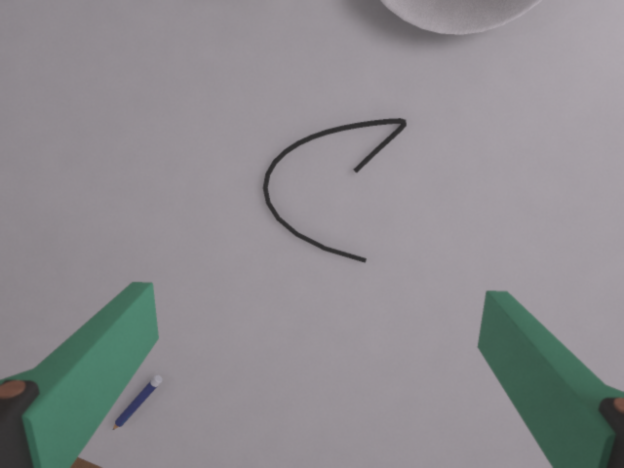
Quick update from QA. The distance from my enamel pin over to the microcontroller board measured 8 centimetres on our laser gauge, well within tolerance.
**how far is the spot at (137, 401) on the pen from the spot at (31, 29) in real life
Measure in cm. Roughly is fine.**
35

